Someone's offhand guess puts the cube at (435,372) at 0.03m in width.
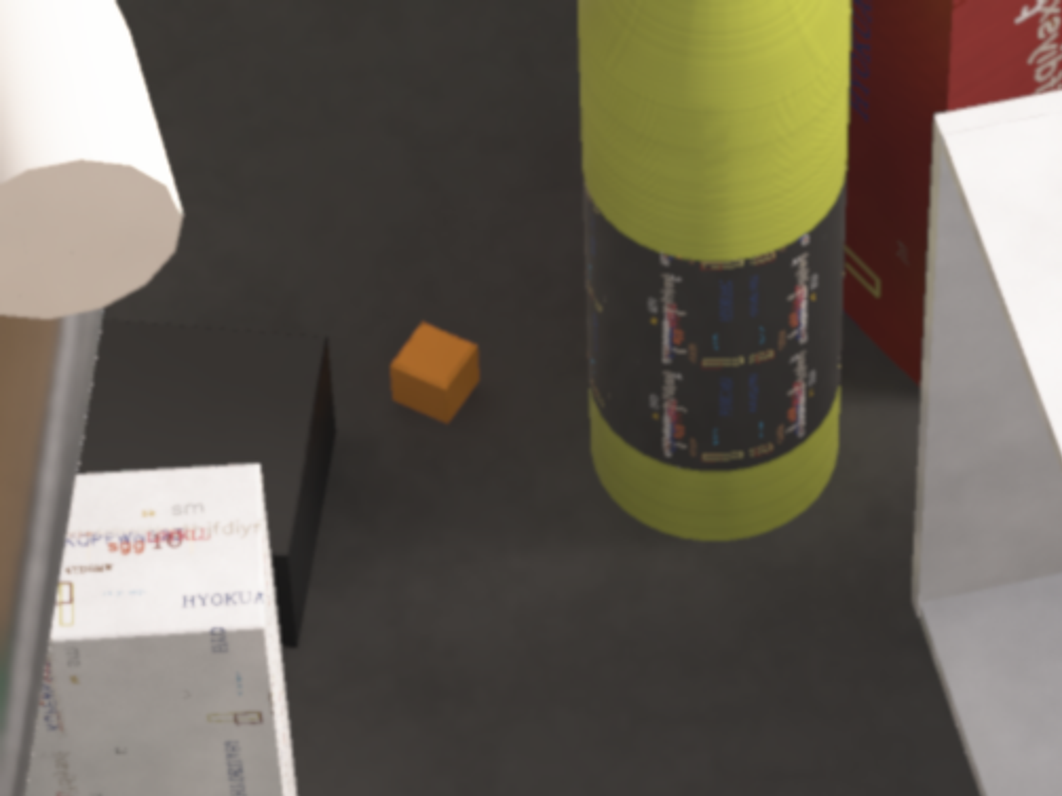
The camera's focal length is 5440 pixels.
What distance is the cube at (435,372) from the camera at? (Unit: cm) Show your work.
Physical size ≈ 3.0 cm
Endpoints: (397, 356), (472, 389)
Apparent size = √((472 - 397)² + (389 - 356)²) = 82 px
Depth = focal length · physical size / apparent size = 5440 · 3.0 / 82 = 199.0 cm
